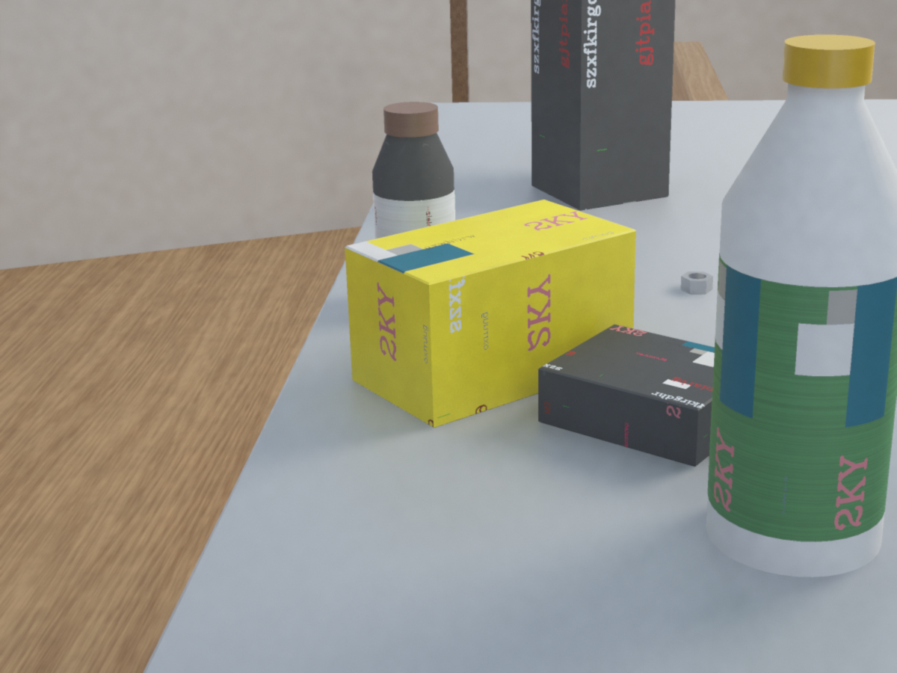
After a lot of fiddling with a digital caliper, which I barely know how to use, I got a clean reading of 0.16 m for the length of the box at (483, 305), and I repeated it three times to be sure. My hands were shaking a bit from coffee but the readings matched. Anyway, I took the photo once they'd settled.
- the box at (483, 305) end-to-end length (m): 0.16
